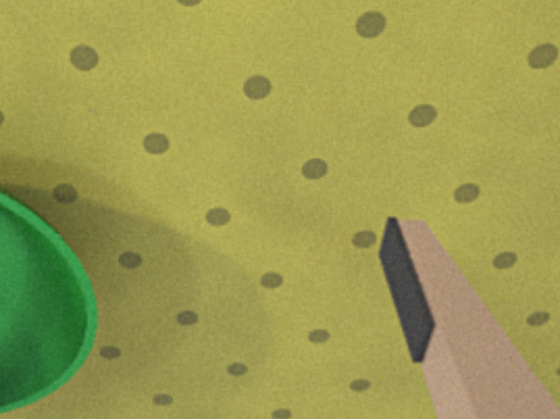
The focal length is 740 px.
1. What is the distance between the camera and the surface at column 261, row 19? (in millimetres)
about 180mm
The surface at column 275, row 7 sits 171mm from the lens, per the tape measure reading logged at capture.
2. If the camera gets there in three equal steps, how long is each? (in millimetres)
57mm
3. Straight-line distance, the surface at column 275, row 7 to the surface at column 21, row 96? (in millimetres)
about 67mm
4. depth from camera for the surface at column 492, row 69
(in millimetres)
about 189mm
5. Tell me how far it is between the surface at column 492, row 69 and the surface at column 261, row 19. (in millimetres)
about 59mm
